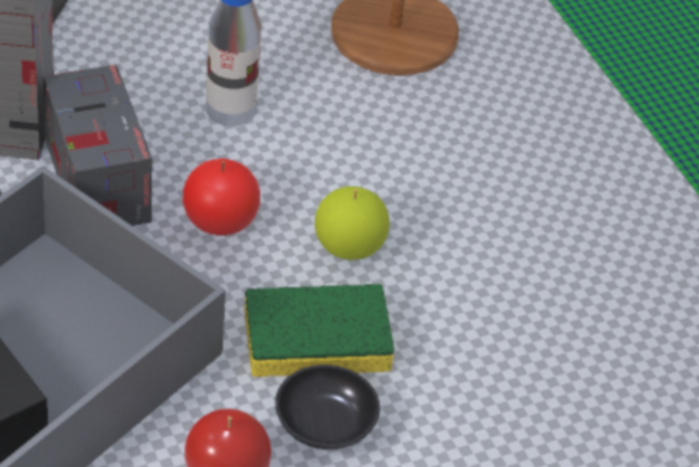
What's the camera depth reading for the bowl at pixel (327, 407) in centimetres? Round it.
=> About 164 cm
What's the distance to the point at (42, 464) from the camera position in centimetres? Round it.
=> About 153 cm
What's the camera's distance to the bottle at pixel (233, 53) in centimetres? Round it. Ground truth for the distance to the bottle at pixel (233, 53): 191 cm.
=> 191 cm
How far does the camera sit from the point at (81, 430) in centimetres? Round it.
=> About 165 cm
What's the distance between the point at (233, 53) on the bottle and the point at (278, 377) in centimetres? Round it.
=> About 32 cm
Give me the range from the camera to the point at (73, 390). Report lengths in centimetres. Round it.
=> About 173 cm
